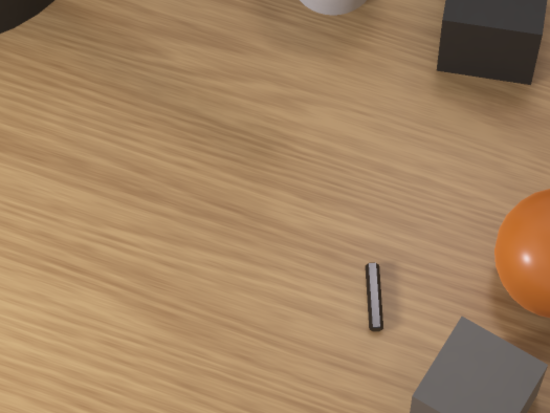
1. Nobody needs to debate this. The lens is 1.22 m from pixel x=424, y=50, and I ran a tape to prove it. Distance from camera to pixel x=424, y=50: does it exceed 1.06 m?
yes
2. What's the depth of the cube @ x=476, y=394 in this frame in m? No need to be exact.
1.05 m
